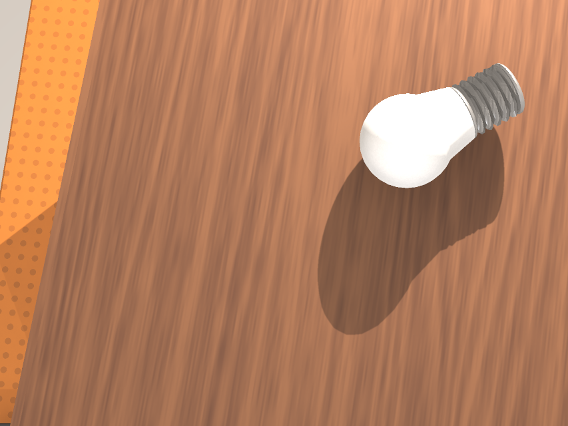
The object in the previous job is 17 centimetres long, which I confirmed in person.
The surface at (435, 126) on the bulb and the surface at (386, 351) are 10 centimetres apart.
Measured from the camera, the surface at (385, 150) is 40 centimetres away.
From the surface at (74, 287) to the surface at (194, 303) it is 5 centimetres.
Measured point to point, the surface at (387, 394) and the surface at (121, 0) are 22 centimetres apart.
